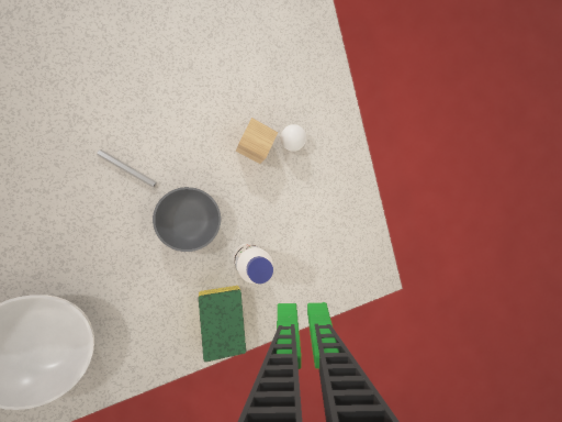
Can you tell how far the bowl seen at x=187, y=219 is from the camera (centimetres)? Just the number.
38.6
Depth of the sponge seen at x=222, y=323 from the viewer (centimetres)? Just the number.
37
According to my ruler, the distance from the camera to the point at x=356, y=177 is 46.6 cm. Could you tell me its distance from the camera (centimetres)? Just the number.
46.6
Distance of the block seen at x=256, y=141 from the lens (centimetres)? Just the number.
37.8
